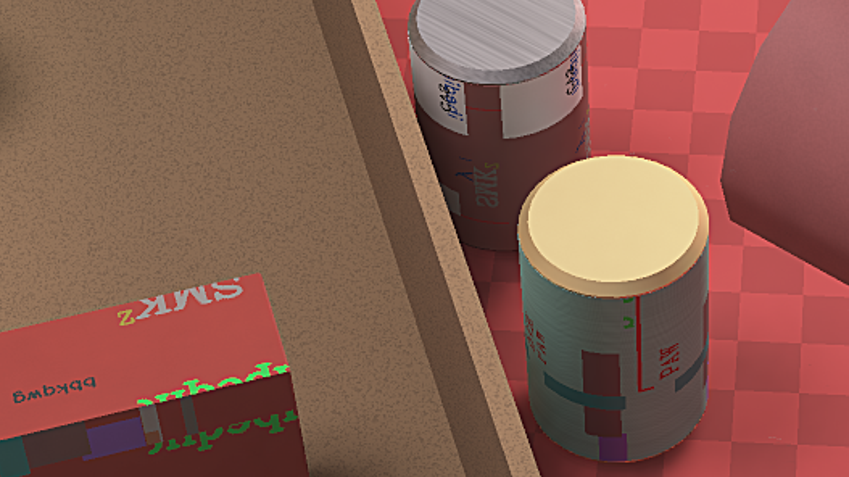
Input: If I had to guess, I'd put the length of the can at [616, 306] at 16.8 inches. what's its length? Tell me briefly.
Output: Probably 4.9 inches.
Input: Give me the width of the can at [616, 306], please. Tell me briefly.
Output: About 2.8 inches across.
